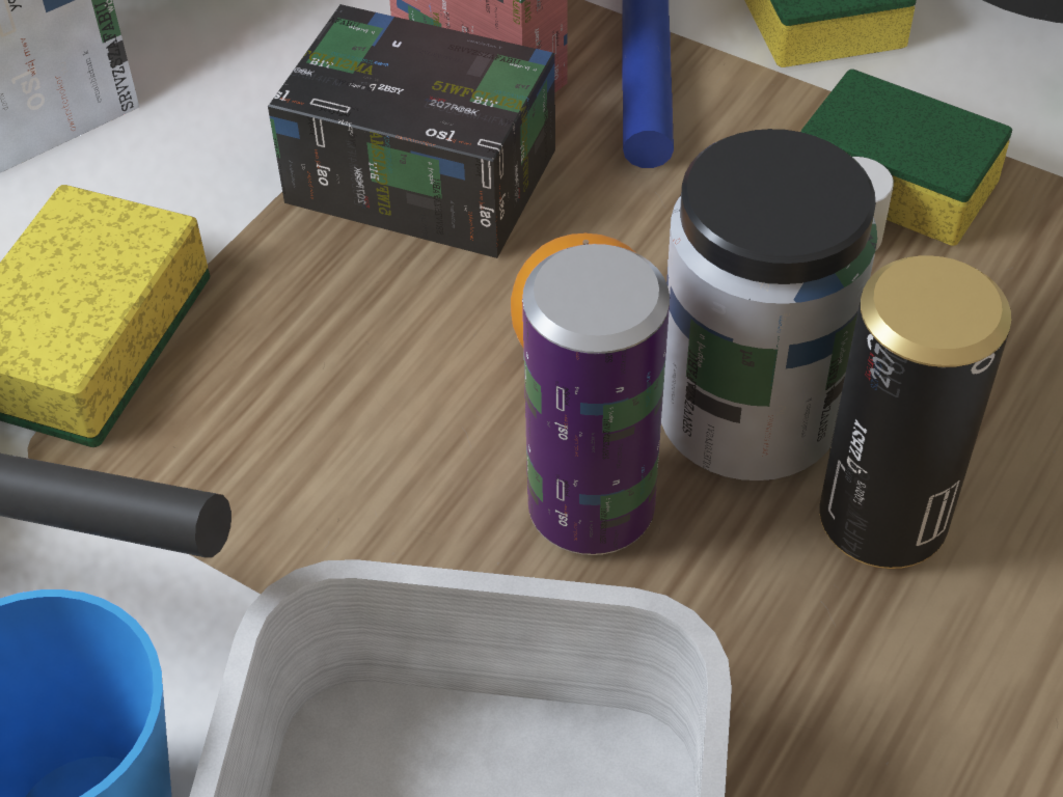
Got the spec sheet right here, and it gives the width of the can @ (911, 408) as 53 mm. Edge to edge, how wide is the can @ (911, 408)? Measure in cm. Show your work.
Actual size: about 5.3 cm (from the question)
Answer: 5.3 cm
